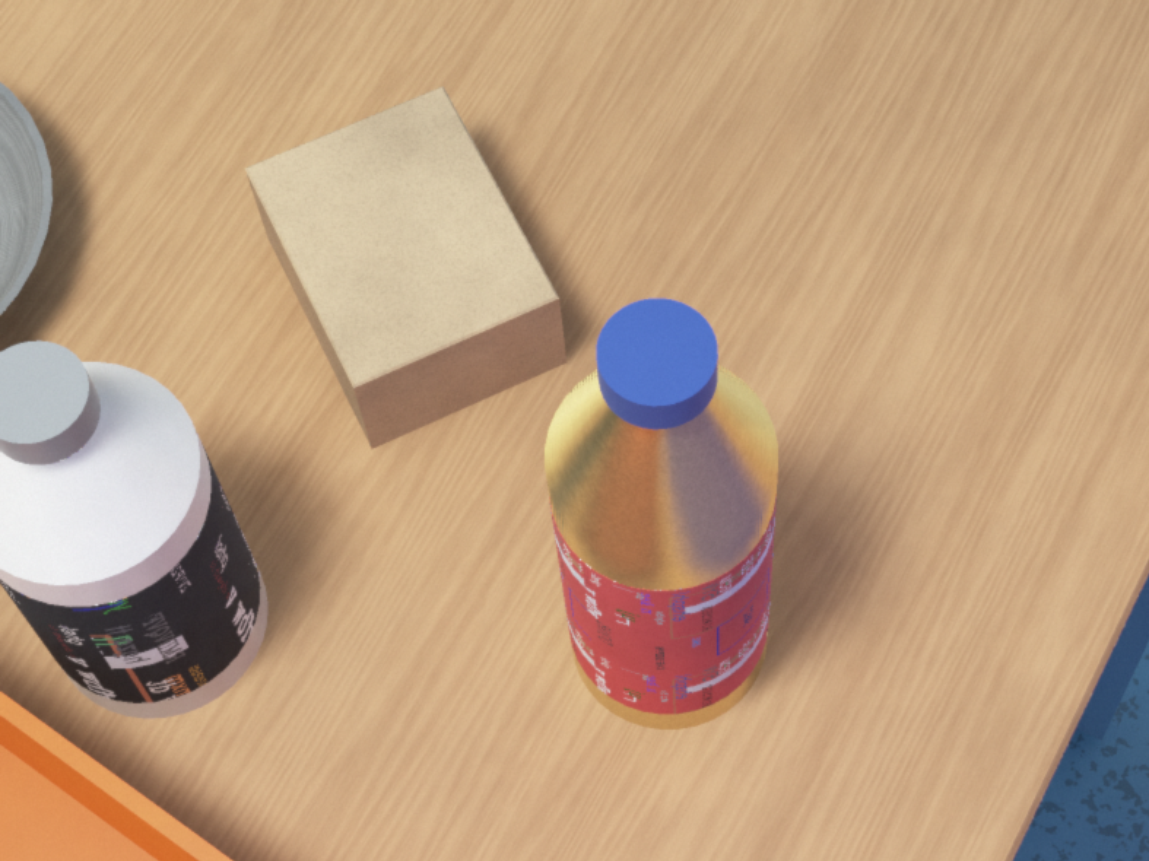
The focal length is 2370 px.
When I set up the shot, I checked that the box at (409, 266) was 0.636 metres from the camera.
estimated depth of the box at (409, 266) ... 0.636 metres
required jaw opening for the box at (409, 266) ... 0.062 metres
